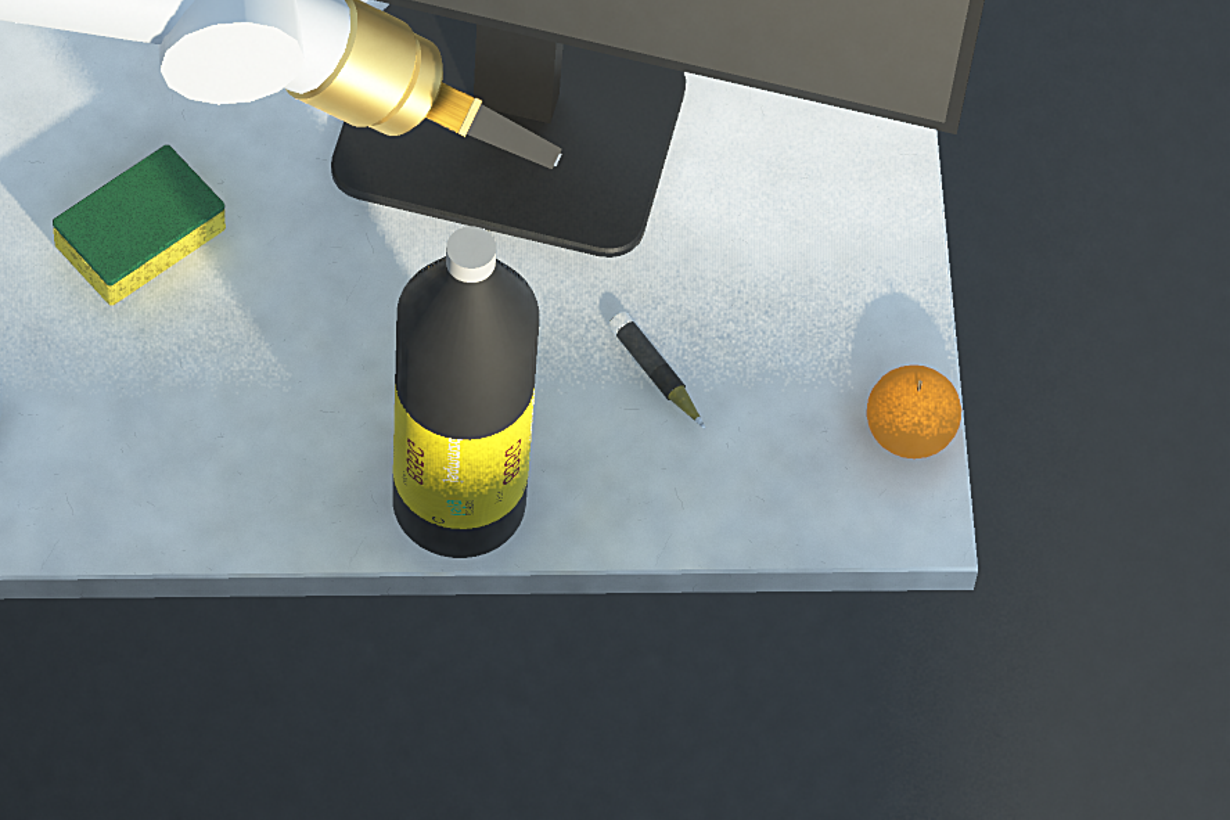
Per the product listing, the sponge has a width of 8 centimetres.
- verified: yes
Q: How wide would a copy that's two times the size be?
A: 16 centimetres
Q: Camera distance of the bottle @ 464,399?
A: 321 centimetres
